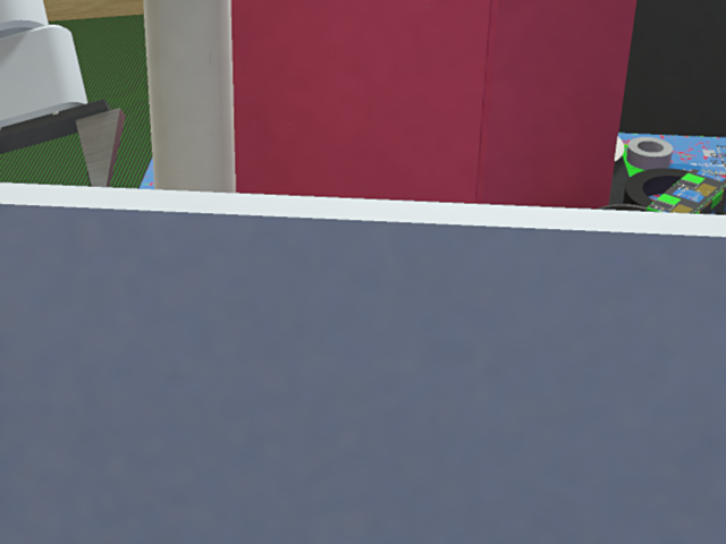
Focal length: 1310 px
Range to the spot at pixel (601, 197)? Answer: approx. 137 centimeters
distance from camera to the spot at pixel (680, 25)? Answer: approx. 186.4 centimeters
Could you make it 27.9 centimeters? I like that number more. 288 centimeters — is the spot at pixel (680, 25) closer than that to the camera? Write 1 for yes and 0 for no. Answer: 1
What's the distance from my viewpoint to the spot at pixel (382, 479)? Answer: approx. 67.3 centimeters
